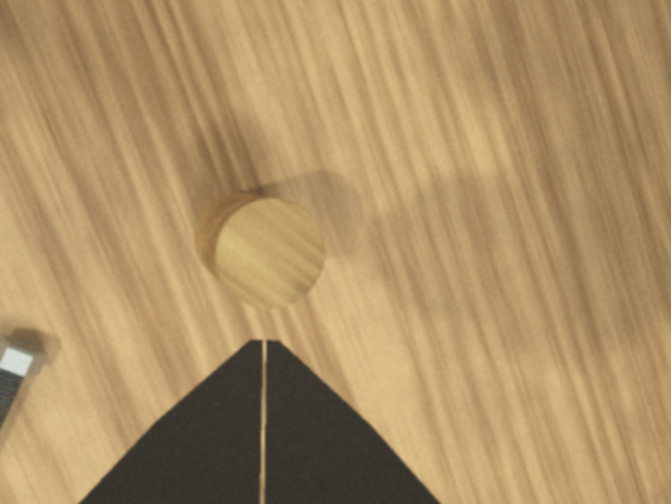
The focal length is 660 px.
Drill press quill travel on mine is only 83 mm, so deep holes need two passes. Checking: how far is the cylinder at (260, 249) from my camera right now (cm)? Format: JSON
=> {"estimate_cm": 23.8}
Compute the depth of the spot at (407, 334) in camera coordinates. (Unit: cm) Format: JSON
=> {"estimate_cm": 33.4}
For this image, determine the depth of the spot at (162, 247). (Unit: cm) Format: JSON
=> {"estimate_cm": 29}
